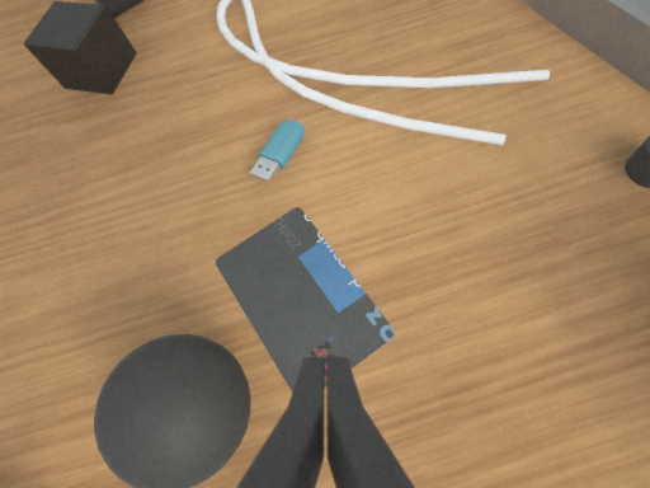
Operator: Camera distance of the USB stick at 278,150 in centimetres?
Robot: It's 22.7 centimeters away.
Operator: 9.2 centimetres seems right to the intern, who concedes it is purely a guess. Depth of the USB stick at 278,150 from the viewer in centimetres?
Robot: 22.7 centimeters, roughly.
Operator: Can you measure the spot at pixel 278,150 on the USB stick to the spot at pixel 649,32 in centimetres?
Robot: roughly 19.9 centimeters
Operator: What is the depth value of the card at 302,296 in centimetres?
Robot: The camera is 20.1 centimeters from the card at 302,296.
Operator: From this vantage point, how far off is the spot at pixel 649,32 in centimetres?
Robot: It's 20.8 centimeters away.
